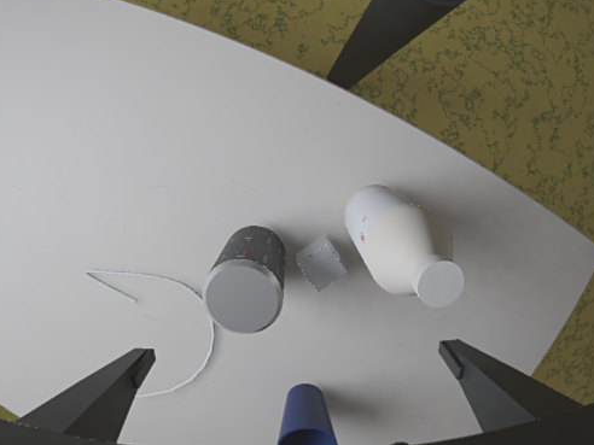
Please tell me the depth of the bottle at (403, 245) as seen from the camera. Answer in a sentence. The bottle at (403, 245) has a depth from the camera of 24.7 centimetres.
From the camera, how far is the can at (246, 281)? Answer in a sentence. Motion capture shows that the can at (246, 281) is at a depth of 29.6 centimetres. Seen from the camera, the can at (246, 281) lies at a depth of 29.6 centimetres.
